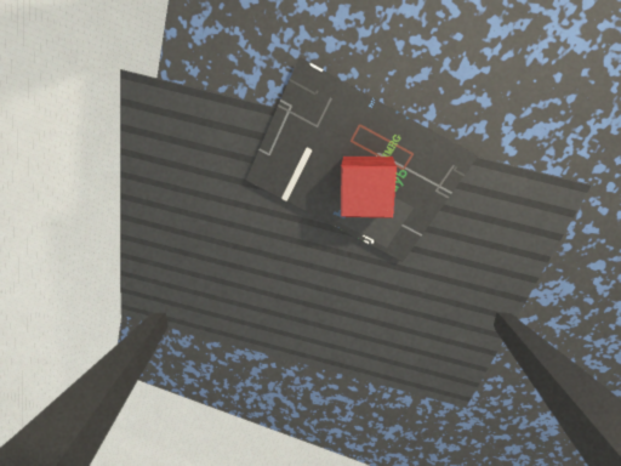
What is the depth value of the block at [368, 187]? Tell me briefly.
Approximately 28 centimetres.
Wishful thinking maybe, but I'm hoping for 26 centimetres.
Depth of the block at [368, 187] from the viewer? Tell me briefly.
28 centimetres, roughly.
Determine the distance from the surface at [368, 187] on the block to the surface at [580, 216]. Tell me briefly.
My estimate is 20.1 centimetres.
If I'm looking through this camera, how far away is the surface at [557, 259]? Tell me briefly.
Roughly 33.7 centimetres from the viewpoint.
